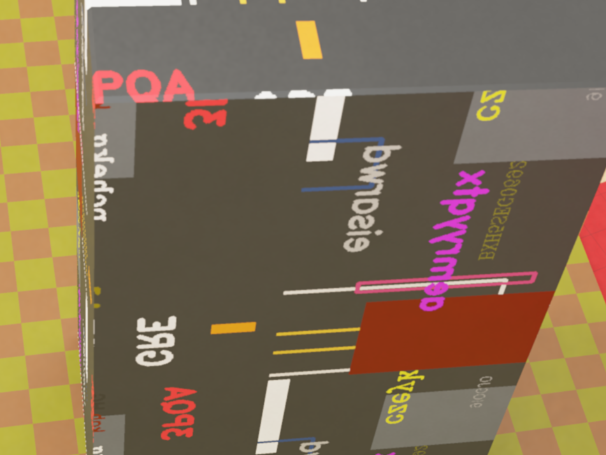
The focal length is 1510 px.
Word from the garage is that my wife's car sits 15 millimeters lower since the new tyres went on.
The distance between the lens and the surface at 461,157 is 280 millimeters.
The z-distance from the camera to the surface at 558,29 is 276 millimeters.
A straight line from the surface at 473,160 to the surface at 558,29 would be 29 millimeters long.
